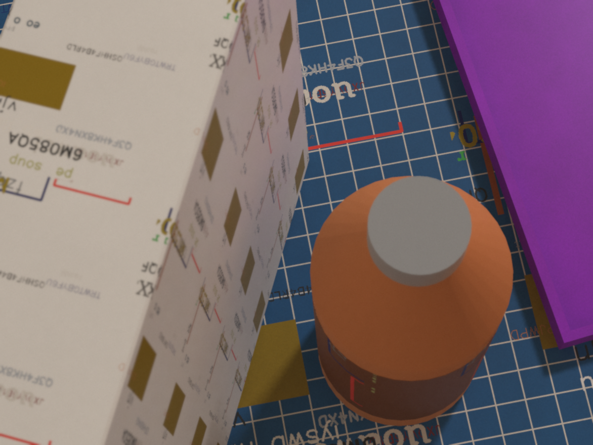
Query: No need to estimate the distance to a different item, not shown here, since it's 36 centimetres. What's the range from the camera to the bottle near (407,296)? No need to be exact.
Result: approx. 38 centimetres
